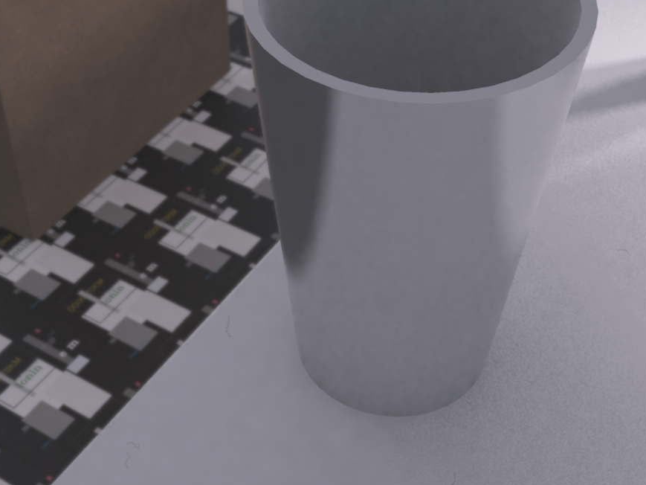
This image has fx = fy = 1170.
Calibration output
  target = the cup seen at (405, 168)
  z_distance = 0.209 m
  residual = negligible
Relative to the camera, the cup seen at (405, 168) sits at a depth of 0.209 m.
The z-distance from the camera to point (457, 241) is 0.226 m.
